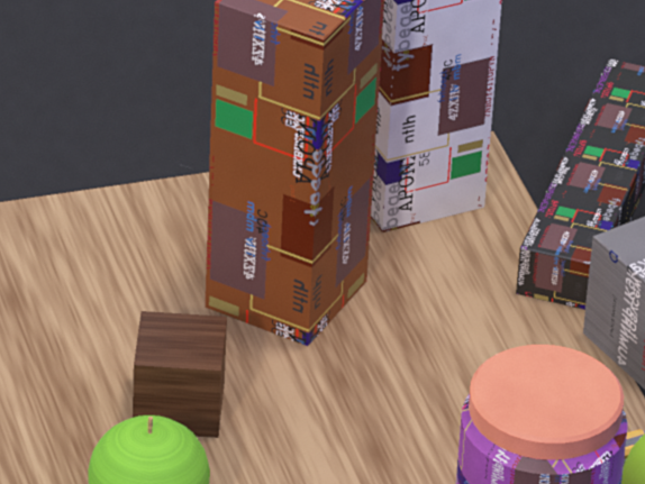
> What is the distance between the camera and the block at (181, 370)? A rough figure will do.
2.3 m
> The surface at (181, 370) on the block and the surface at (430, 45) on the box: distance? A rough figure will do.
0.3 m
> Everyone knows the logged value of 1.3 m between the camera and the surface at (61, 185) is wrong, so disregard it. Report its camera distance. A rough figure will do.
2.5 m
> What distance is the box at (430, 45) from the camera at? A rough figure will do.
2.4 m
